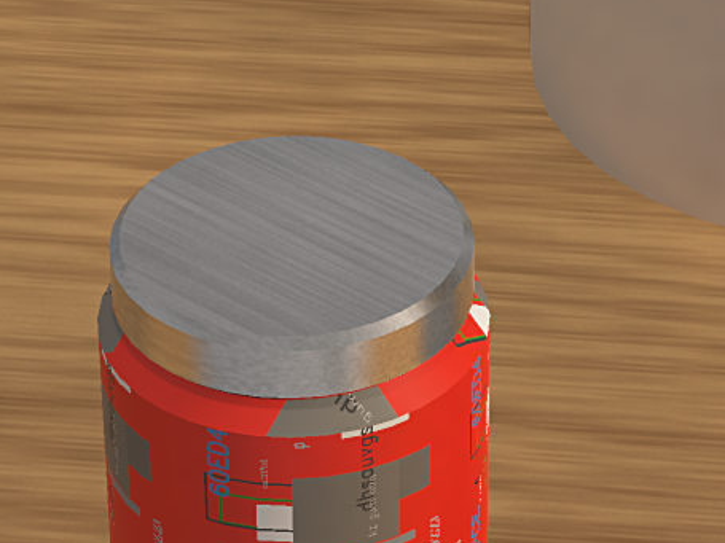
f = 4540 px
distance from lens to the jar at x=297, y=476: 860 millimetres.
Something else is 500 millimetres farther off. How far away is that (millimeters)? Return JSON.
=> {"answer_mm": 1360}
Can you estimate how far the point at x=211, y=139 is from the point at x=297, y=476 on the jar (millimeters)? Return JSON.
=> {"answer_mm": 272}
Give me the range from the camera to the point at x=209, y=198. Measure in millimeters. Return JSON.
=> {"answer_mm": 883}
